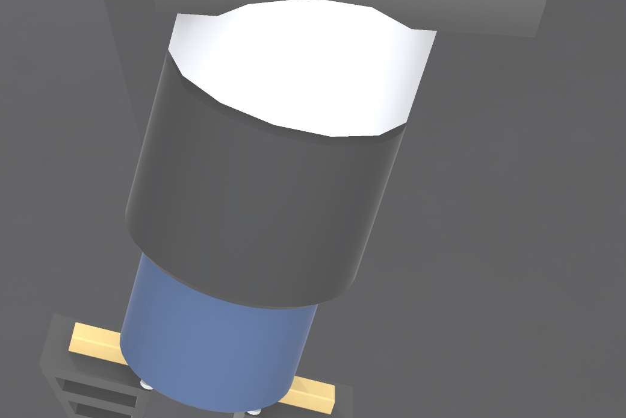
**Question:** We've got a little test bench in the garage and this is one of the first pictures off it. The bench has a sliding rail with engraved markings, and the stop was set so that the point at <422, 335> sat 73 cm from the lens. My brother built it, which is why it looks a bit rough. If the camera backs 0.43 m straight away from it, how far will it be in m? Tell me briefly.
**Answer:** That would be 1.16 m.

